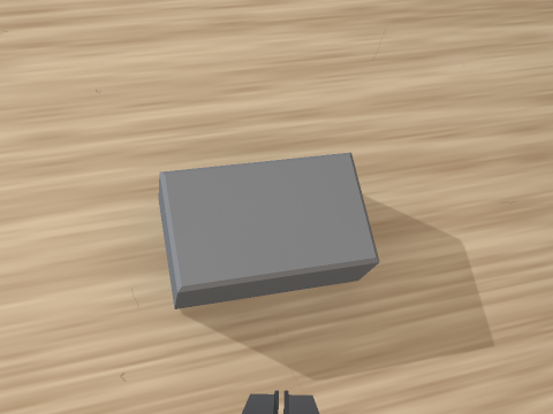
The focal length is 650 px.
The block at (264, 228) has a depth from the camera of 190 millimetres.
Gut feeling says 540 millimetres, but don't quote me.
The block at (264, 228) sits 190 millimetres from the camera.
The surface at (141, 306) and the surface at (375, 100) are 114 millimetres apart.
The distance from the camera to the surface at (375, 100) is 243 millimetres.
